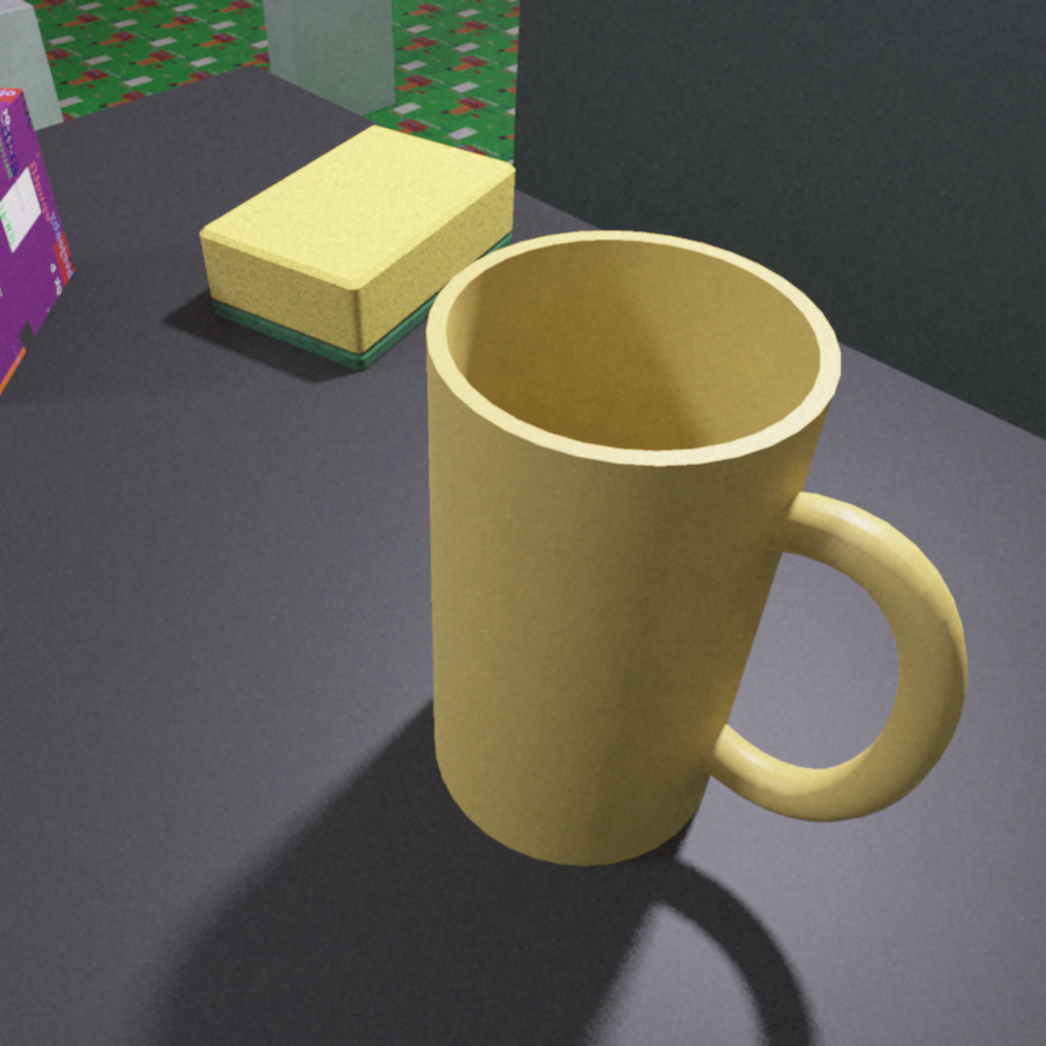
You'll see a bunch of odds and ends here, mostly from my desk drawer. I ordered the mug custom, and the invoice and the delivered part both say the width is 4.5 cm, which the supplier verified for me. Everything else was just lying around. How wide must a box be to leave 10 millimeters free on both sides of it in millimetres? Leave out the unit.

65

